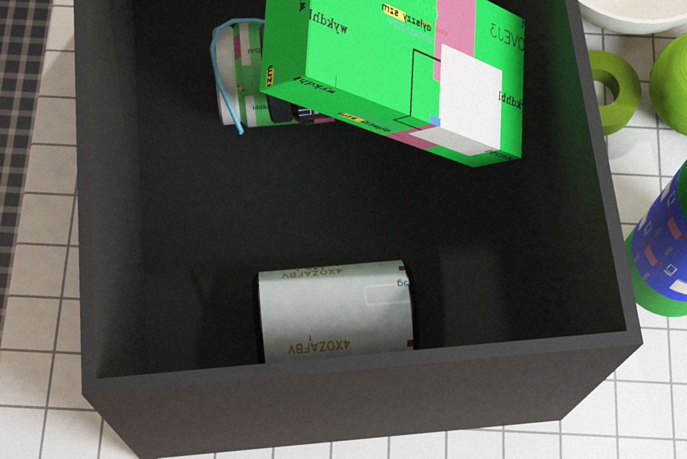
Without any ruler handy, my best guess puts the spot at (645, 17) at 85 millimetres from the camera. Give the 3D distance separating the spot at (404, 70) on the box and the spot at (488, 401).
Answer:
My estimate is 222 millimetres.
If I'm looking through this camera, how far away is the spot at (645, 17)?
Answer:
Roughly 936 millimetres.
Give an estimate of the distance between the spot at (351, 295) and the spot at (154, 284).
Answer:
I'd say 164 millimetres.
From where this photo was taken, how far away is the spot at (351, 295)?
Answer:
It's 776 millimetres away.
